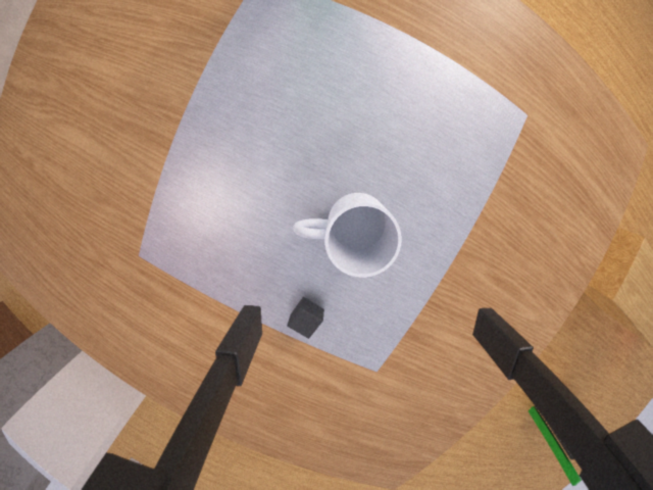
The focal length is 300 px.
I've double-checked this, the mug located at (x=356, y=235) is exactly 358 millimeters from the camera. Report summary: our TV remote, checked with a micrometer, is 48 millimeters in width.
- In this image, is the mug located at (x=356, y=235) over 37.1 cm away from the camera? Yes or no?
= no
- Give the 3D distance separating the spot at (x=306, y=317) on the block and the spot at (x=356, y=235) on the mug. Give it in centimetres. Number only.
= 11.8
